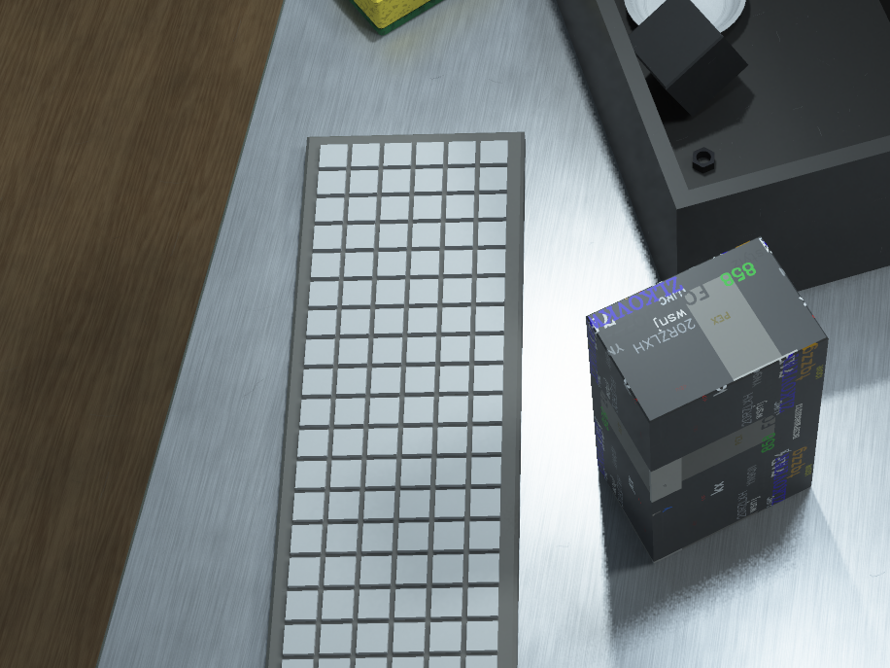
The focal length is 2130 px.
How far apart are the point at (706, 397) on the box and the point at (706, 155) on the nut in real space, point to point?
291 mm.
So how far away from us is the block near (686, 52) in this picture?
1237 mm.
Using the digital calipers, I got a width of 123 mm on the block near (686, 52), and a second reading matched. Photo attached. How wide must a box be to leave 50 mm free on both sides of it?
223 mm.
